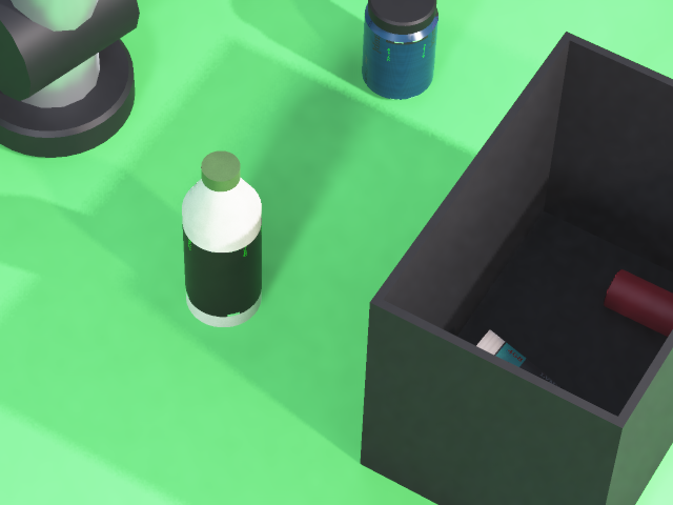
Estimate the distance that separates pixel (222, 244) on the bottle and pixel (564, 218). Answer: 0.32 metres
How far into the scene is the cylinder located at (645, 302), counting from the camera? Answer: 1.94 metres
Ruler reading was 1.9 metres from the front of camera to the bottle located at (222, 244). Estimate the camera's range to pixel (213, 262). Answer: 1.92 metres
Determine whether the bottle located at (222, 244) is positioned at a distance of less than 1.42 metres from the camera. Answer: Nope
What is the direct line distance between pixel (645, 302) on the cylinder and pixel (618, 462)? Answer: 0.27 metres
